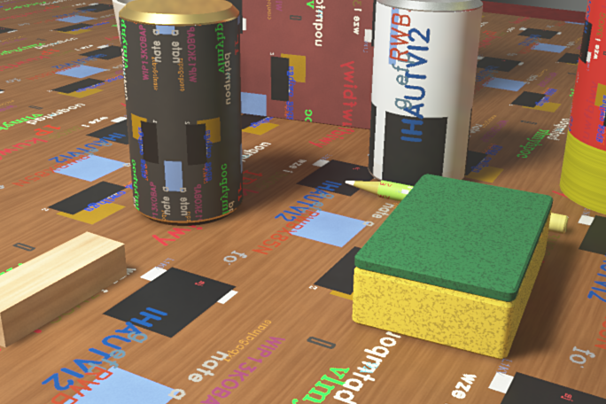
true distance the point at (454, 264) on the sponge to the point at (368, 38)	29 centimeters
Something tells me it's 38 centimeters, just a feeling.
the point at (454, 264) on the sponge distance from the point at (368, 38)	29 centimeters
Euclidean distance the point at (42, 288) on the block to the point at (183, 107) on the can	12.4 centimeters
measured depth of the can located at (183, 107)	42.7 centimeters
